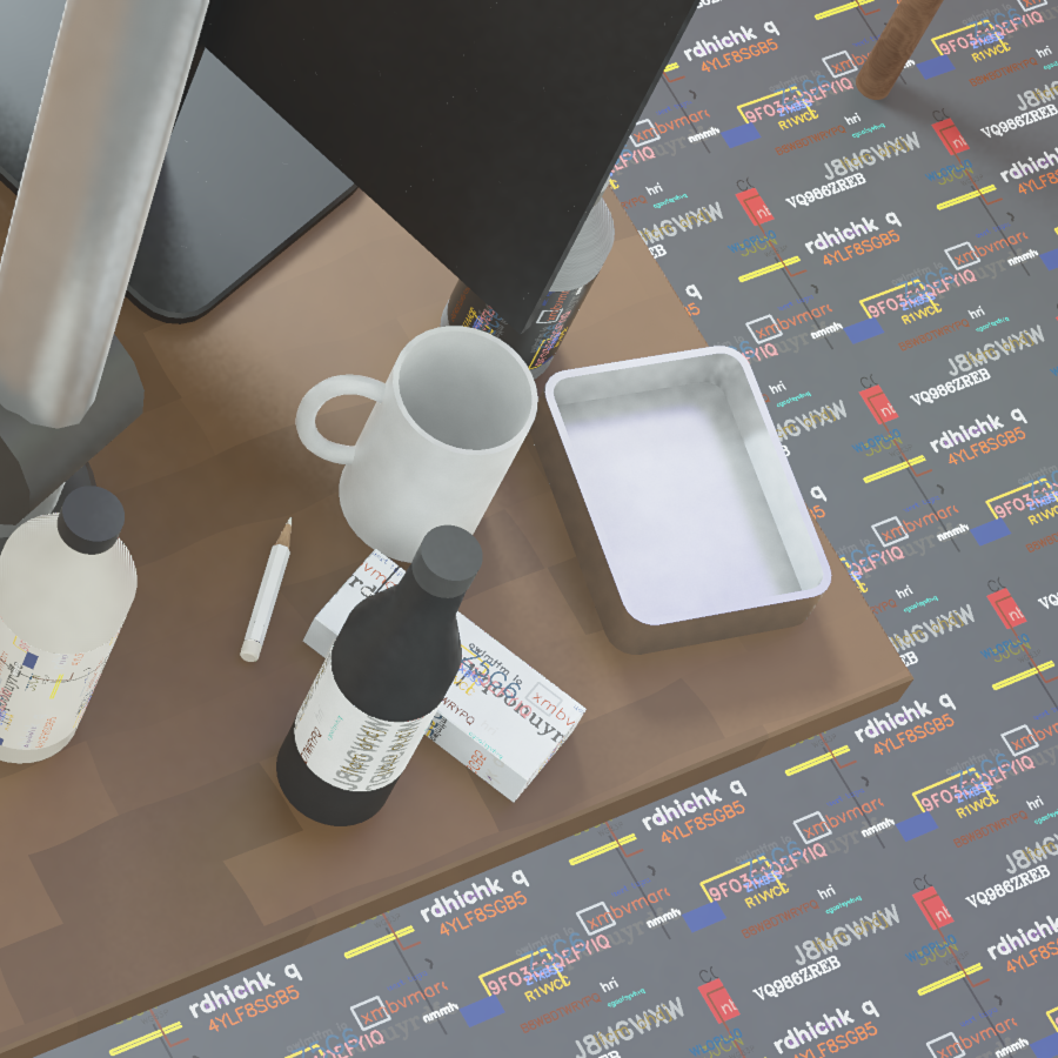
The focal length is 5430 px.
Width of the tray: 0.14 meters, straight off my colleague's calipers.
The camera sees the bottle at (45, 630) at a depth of 2.87 meters.
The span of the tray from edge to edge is 0.14 meters.
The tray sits 3.19 meters from the camera.
